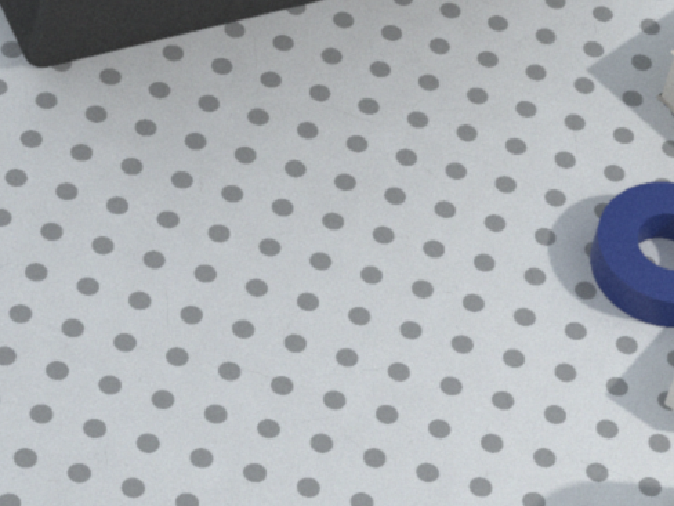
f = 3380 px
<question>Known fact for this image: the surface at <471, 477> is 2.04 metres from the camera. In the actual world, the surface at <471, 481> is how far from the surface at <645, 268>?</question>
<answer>~0.19 metres</answer>
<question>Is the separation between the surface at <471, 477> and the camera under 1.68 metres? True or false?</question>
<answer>False</answer>
